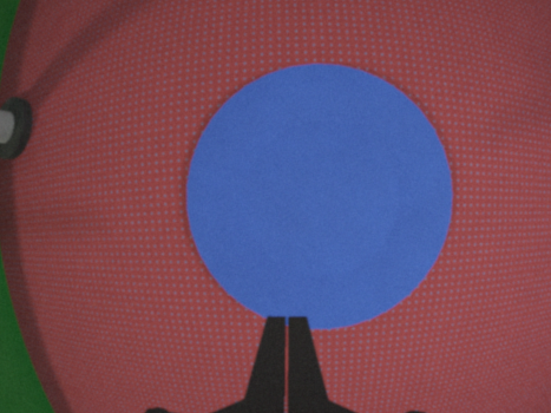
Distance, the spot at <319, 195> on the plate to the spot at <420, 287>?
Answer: ~149 mm
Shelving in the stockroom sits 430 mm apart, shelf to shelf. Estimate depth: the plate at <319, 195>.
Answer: ~278 mm
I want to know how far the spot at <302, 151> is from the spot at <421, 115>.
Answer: ~124 mm
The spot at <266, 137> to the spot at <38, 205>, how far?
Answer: ~322 mm
